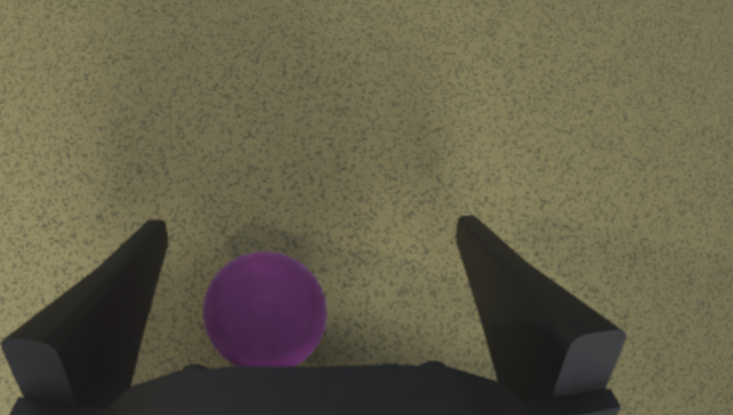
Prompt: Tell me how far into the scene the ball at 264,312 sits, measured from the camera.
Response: 12.9cm

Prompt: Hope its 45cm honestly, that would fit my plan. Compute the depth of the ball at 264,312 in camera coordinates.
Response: 12.9cm

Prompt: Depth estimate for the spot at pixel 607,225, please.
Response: 19cm

